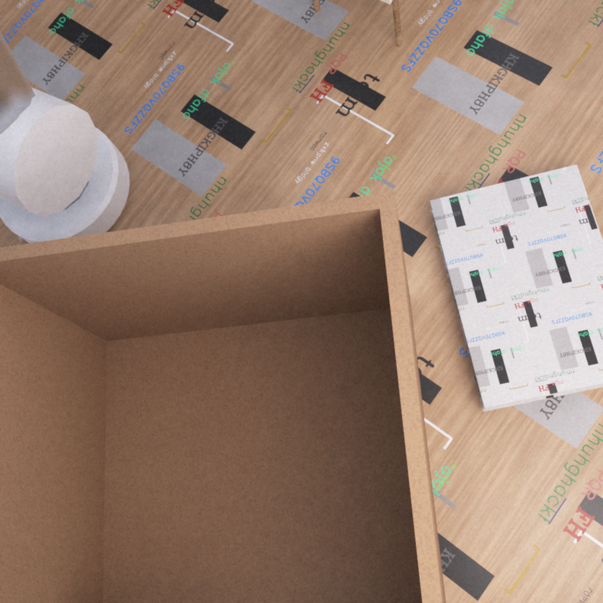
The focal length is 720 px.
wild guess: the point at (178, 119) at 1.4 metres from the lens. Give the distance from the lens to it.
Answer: 0.751 metres
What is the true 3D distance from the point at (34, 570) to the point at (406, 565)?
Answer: 0.286 metres
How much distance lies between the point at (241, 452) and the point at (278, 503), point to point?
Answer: 0.055 metres
